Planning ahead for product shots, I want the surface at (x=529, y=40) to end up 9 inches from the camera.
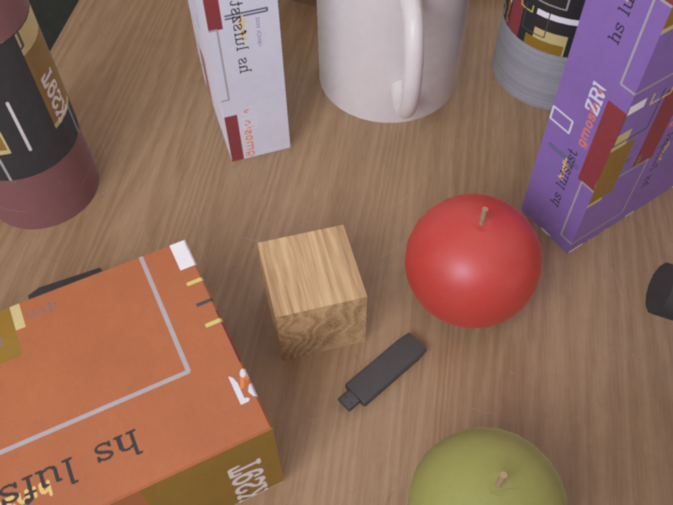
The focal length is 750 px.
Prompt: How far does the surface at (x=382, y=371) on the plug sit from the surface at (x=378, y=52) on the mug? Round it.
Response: 7 inches

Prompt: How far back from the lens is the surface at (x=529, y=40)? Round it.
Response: 17 inches

